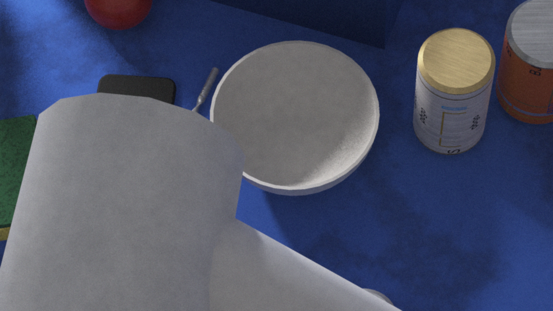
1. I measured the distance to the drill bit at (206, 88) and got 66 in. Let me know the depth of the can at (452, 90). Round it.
around 59 in
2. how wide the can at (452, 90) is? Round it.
around 3 in
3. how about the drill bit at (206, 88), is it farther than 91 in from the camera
no
